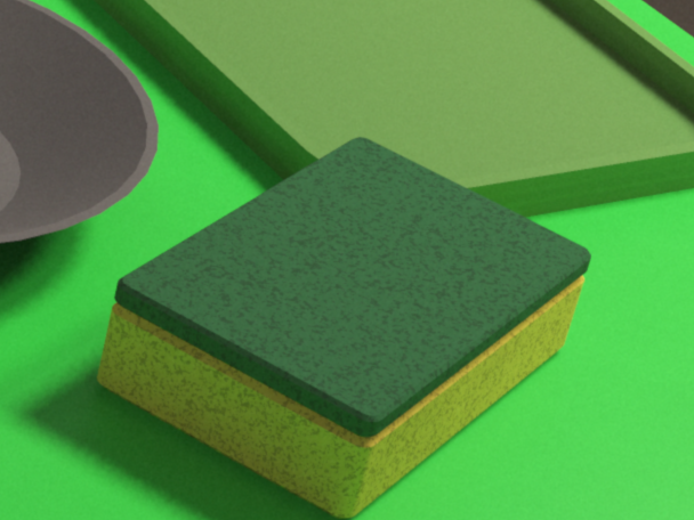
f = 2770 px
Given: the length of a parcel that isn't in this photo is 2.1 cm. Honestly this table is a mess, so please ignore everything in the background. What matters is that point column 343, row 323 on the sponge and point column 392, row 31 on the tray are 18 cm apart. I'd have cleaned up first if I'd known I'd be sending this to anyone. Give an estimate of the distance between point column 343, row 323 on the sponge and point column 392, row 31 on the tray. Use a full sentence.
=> As the crow flies, point column 343, row 323 on the sponge to point column 392, row 31 on the tray is 18 cm.
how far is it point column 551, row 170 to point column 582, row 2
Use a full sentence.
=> The straight-line distance between point column 551, row 170 and point column 582, row 2 is 10.2 cm.
